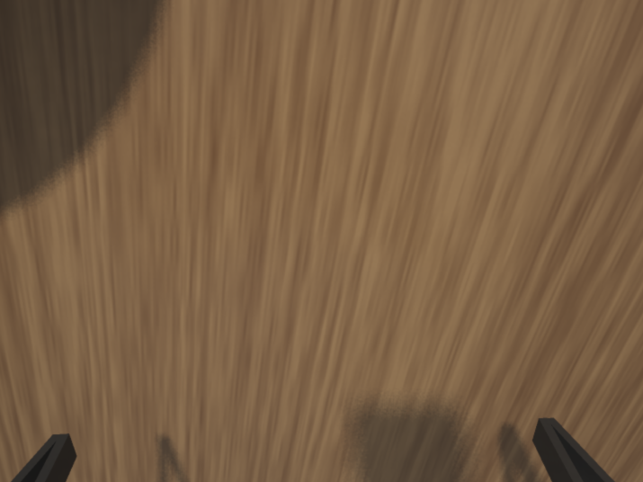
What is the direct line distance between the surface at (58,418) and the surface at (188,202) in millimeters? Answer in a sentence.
The Euclidean distance from the surface at (58,418) to the surface at (188,202) measures 91 mm.

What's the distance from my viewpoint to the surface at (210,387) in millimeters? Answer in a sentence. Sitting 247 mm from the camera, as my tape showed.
The camera depth at the surface at (210,387) is 247 mm.

